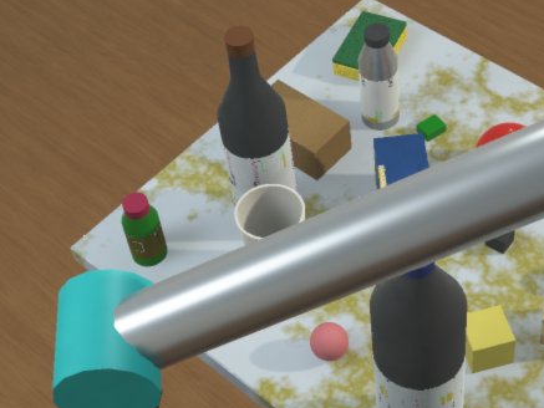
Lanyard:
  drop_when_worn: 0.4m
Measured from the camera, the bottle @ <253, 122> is 1.327m away.
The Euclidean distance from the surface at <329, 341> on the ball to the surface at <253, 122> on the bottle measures 0.25m.
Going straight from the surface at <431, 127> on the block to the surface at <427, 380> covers 0.479m.
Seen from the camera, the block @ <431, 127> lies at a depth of 1.546m.
